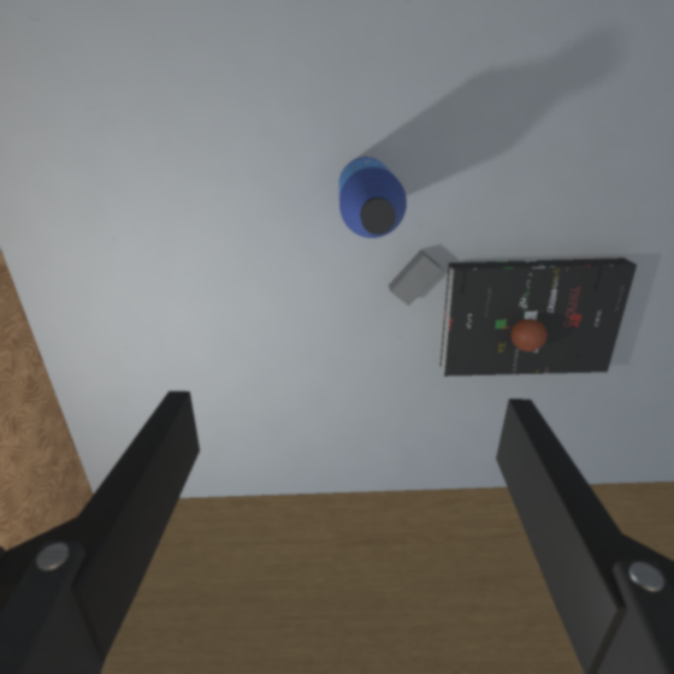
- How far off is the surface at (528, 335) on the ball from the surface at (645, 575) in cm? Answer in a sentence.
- The 3D distance between the surface at (528, 335) on the ball and the surface at (645, 575) comes to 54 cm.
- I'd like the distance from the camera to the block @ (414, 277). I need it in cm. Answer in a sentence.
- Measured from the camera, the block @ (414, 277) is 58.3 cm away.
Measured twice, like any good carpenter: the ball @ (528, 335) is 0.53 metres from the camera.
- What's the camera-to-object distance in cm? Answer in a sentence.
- The distance between the lens and the ball @ (528, 335) is 53 cm.
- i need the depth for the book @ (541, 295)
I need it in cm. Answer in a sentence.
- Seen from the camera, the book @ (541, 295) lies at a depth of 54.7 cm.
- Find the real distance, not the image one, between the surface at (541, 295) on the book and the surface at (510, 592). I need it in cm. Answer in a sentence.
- Taking depth into account, the surface at (541, 295) on the book and the surface at (510, 592) are 179.5 cm apart.
